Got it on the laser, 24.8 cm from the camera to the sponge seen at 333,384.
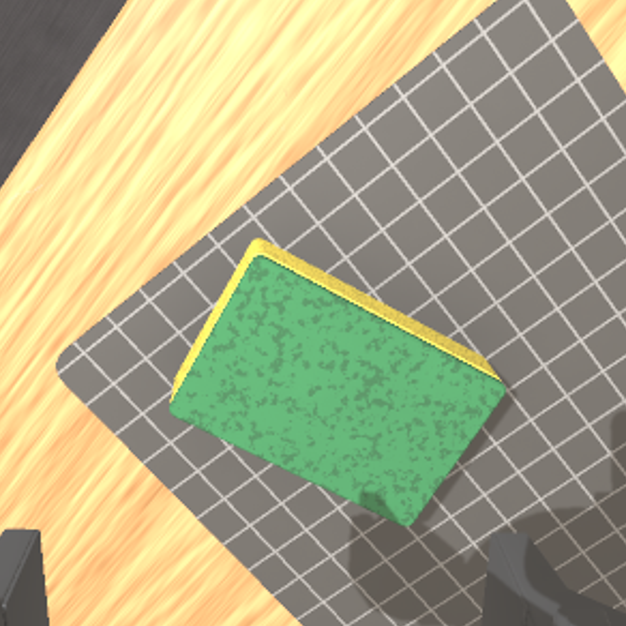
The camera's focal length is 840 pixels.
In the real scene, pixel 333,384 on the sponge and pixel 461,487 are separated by 7.3 cm, point to point.
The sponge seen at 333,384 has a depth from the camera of 24.8 cm.
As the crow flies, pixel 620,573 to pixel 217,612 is 14.6 cm.
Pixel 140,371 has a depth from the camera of 26.7 cm.
